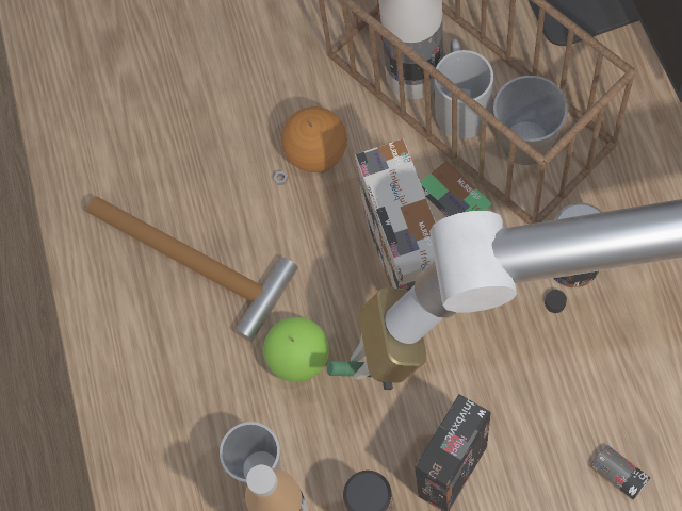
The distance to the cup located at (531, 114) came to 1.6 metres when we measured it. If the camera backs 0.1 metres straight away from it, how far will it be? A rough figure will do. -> That comes to 1.7 metres.
